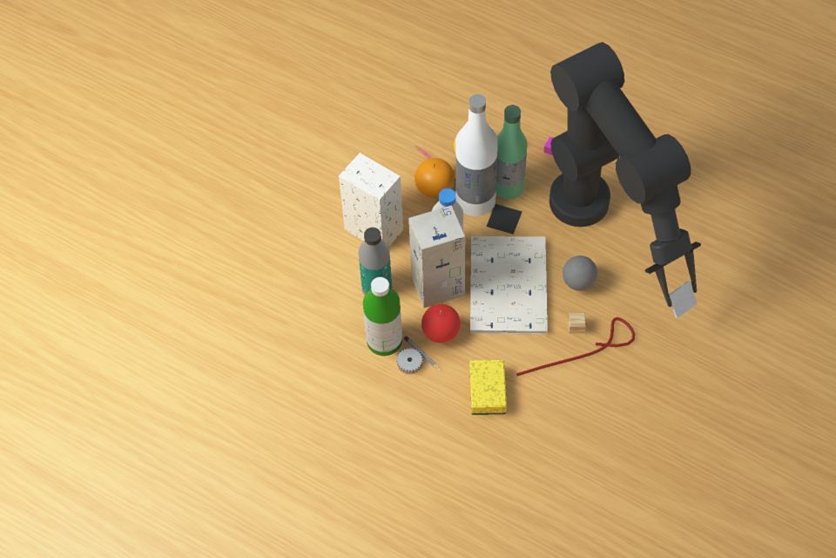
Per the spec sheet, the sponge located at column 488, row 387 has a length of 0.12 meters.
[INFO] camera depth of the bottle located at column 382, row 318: 3.23 meters
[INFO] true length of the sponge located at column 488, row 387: 0.12 meters
